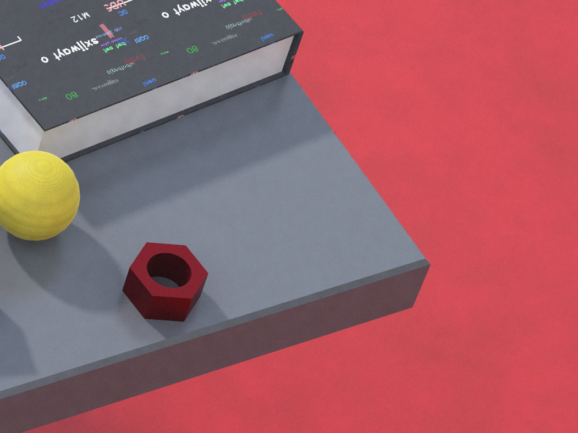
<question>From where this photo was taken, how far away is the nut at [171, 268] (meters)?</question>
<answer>Roughly 1.23 metres.</answer>
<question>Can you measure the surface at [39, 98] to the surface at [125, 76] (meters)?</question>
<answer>Roughly 0.04 metres.</answer>
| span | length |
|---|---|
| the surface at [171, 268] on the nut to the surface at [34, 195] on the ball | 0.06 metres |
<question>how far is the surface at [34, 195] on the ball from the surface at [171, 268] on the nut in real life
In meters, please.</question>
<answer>0.06 metres.</answer>
